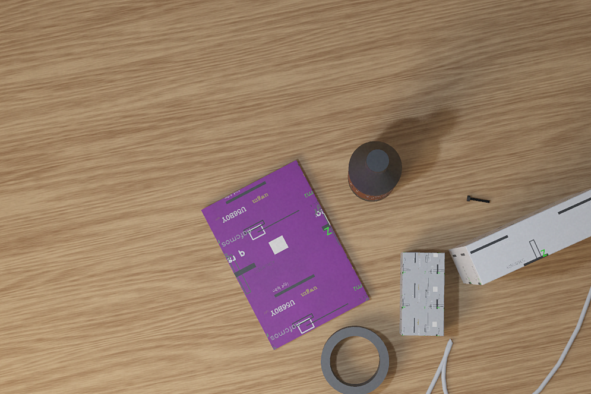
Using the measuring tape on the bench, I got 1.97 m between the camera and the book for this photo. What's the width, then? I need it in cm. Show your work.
Depth: about 197.0 cm (your figure)
Opposite edges: (237, 279), (332, 229)
Size in the image = sqrt((332 - 237)^2 + (279 - 229)^2) = 107 px
Focal length: about 1280 px
Actual size = depth * size in the image / focal length = 197.0 * 107 / 1280 = 16.5 cm
